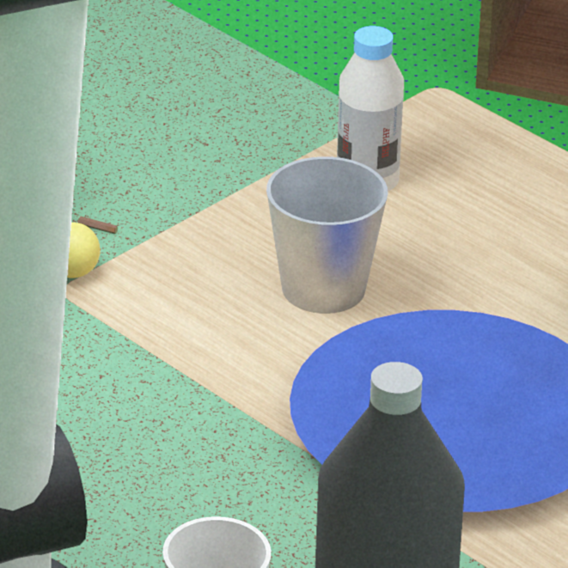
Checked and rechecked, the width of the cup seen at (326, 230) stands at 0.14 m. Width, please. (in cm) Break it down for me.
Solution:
True size = 14.0 cm, as given
No estimate is needed, so the answer is 14.0 cm.
